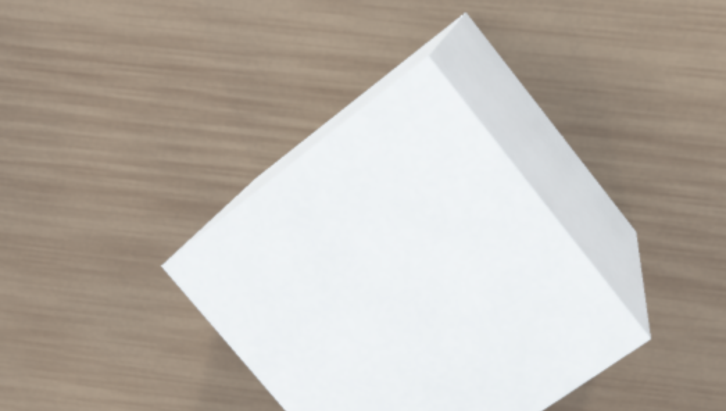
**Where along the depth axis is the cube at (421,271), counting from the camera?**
The camera sees the cube at (421,271) at a depth of 12.9 centimetres.

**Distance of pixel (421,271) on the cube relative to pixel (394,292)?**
Taking depth into account, pixel (421,271) on the cube and pixel (394,292) are 0.4 centimetres apart.

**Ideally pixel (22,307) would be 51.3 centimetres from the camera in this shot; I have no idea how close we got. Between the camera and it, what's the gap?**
Relative to the camera, pixel (22,307) sits at a depth of 18.5 centimetres.

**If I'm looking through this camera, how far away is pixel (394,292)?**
The camera is separated from pixel (394,292) by 13 centimetres.

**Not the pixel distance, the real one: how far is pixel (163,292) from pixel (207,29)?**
The 3D distance between pixel (163,292) and pixel (207,29) comes to 4.2 centimetres.

